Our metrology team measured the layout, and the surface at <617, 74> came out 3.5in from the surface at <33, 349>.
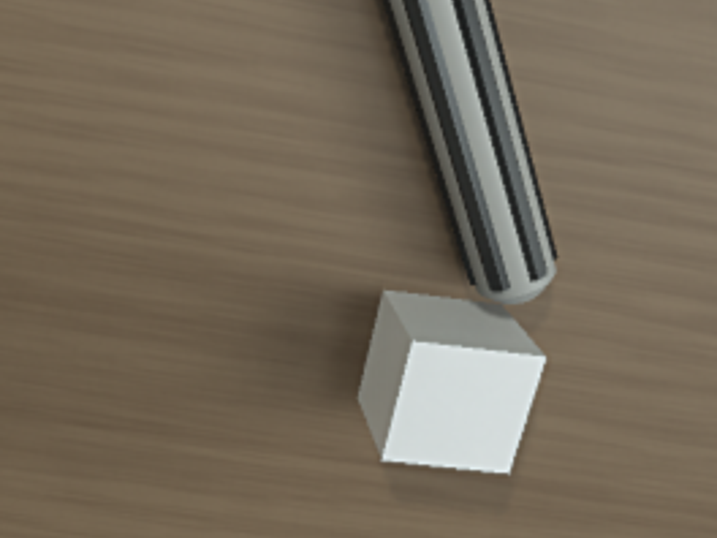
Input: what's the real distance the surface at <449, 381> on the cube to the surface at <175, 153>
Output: about 1.9in
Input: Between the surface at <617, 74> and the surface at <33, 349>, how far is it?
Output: 3.5in
